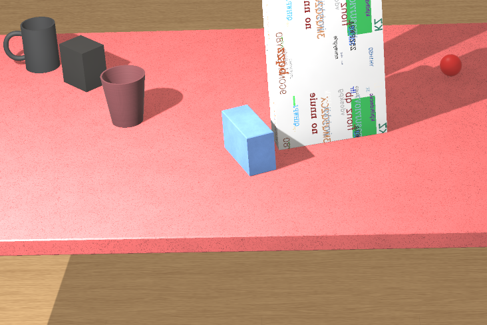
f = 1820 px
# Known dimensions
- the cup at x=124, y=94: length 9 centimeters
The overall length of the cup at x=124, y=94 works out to 9 centimeters.
